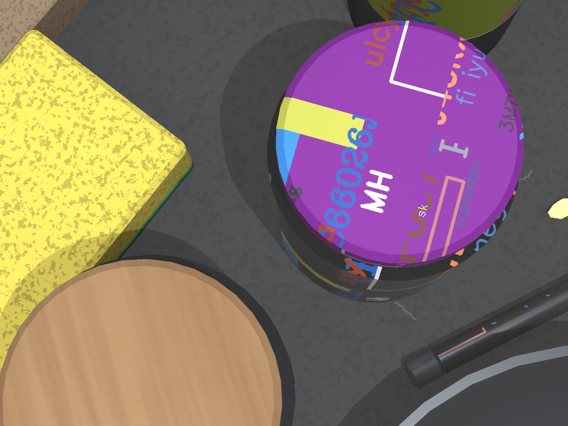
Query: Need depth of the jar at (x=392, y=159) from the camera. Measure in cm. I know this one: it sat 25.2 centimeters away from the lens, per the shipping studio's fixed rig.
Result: 25.2 centimeters.
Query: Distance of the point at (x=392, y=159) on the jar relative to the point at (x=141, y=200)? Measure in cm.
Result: 9.8 centimeters.
